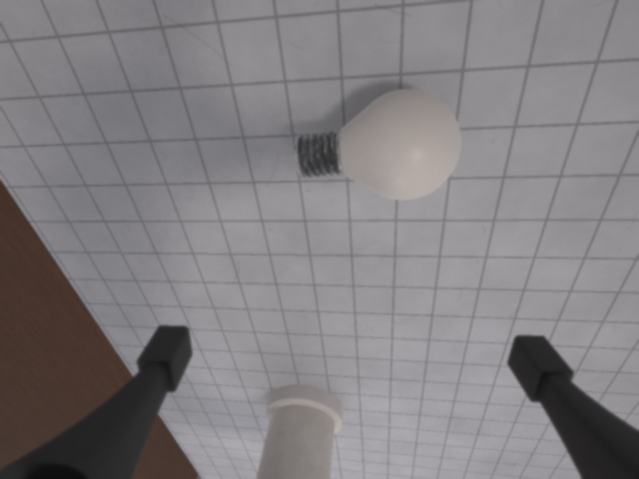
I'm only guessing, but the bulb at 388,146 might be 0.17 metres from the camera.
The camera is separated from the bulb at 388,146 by 0.187 metres.
